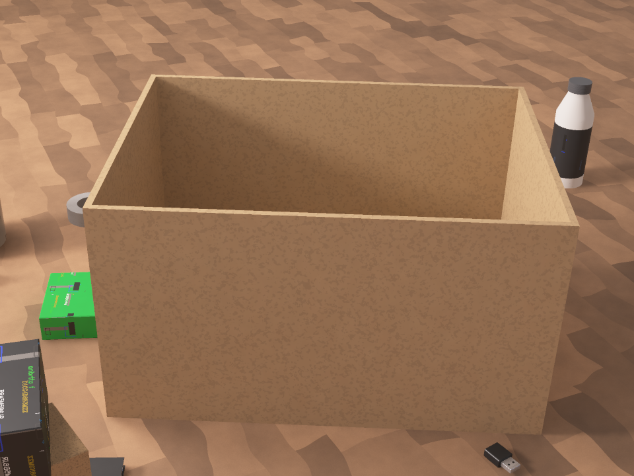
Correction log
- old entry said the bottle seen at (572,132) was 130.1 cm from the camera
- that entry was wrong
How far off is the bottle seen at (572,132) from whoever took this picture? 126 cm.
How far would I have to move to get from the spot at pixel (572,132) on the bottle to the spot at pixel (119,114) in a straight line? 68.3 cm.
